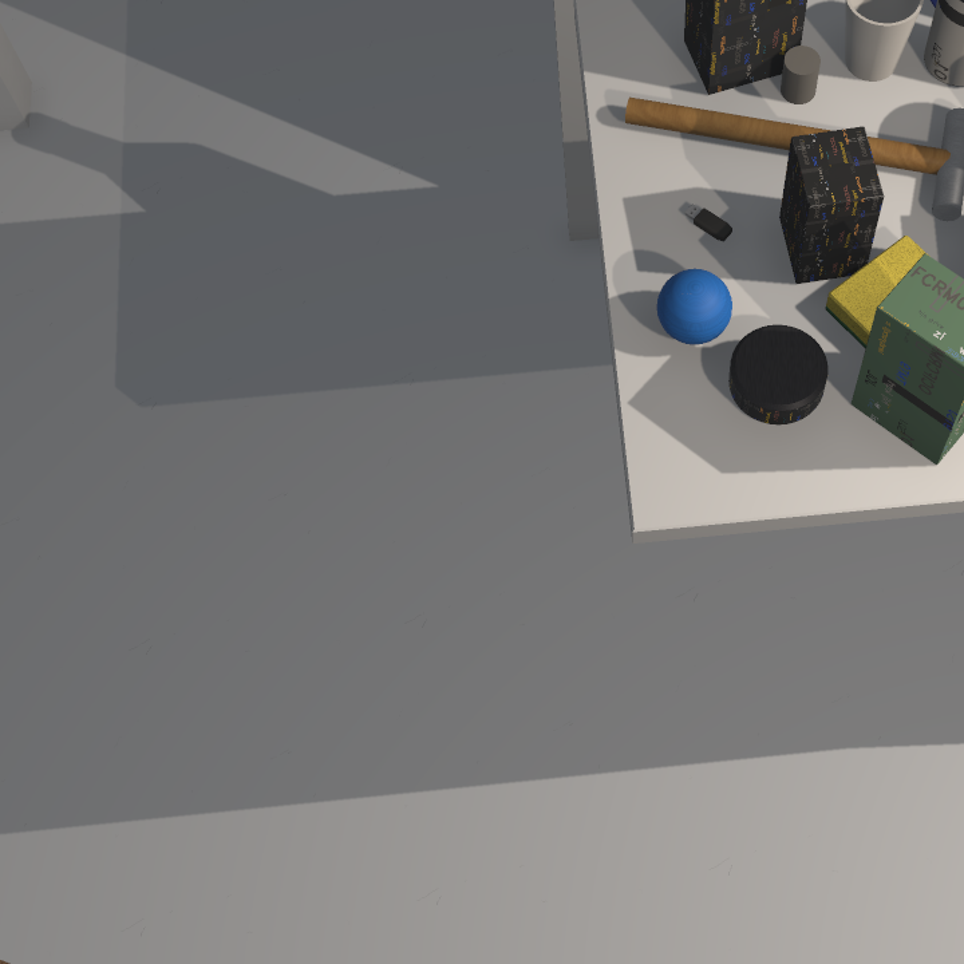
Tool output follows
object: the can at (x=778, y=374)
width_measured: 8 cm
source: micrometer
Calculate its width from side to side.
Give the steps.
Real span ≈ 8.0 cm (as stated)
Answer: 8.0 cm
